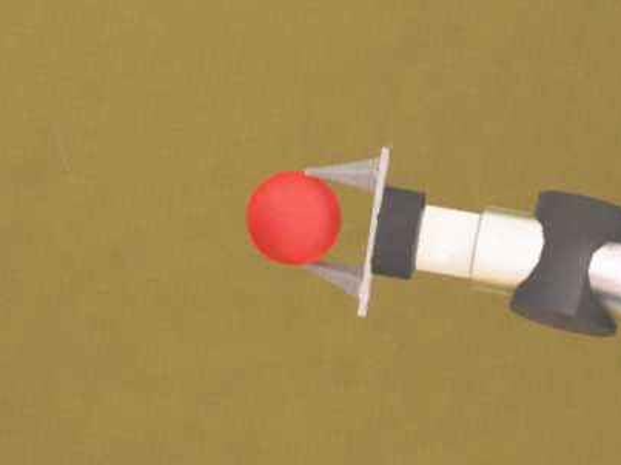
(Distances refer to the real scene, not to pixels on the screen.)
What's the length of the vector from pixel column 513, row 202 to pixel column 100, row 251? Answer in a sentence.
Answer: The segment joining pixel column 513, row 202 and pixel column 100, row 251 has a length of 0.35 metres.
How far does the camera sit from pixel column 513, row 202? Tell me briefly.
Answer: Pixel column 513, row 202 sits 5.34 metres from the camera.
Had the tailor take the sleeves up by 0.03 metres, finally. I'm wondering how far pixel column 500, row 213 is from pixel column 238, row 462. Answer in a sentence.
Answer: From pixel column 238, row 462 to pixel column 500, row 213 it is 0.9 metres.
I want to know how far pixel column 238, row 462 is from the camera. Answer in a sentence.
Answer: Along the camera's viewing axis, pixel column 238, row 462 is 5.32 metres out.
